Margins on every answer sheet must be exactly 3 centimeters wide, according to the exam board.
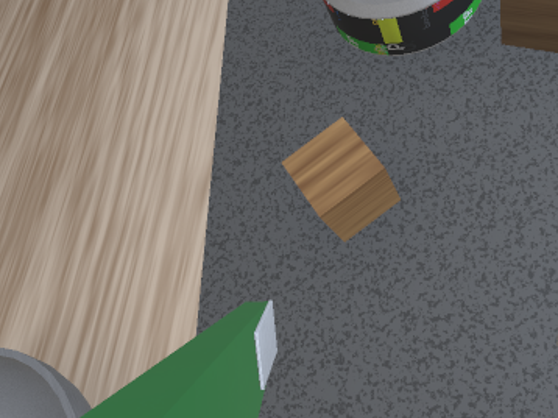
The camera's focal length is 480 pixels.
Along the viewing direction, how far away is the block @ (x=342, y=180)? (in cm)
Around 19 centimeters
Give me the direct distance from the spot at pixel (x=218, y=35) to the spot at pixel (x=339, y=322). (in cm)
Around 19 centimeters
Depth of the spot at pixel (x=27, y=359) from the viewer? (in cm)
Around 22 centimeters
